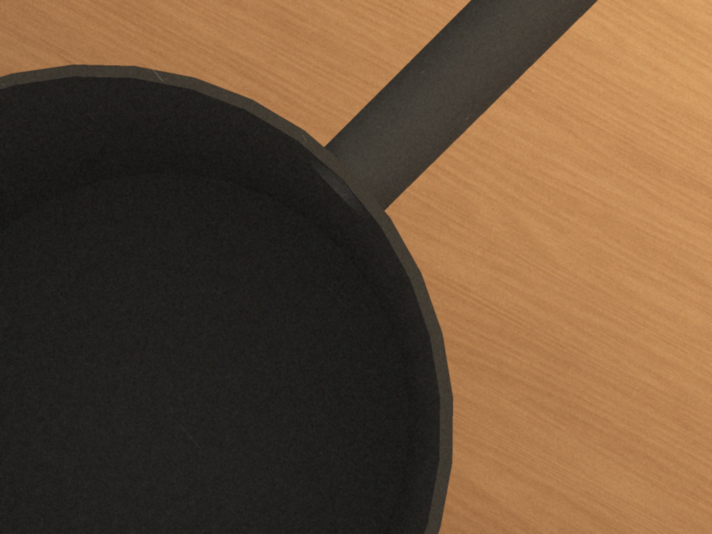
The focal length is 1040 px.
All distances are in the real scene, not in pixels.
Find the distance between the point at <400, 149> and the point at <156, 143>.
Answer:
3.6 in
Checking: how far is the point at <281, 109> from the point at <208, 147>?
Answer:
2.1 in
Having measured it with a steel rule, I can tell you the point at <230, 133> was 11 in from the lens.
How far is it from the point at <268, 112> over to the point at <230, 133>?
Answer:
1.2 in
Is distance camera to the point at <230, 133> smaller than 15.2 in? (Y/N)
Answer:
Y
